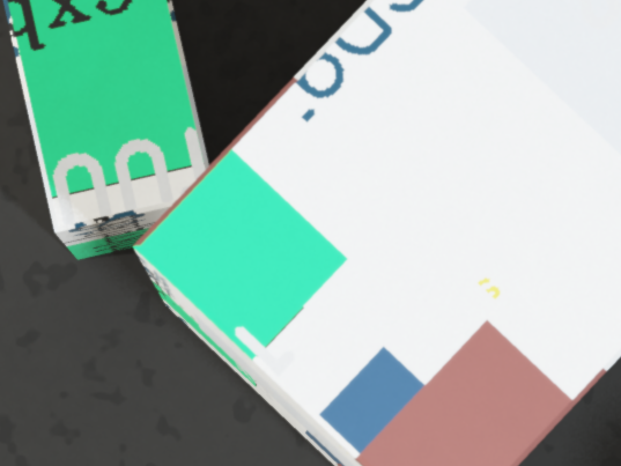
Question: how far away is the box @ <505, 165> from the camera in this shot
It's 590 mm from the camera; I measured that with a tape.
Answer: 590 mm.

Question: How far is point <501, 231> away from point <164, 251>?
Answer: Around 59 mm.

